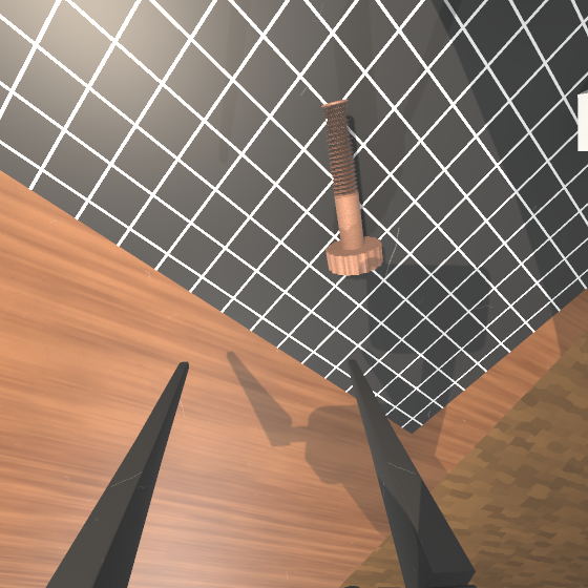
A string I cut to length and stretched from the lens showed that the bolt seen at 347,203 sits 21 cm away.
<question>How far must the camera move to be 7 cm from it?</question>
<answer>14 cm.</answer>
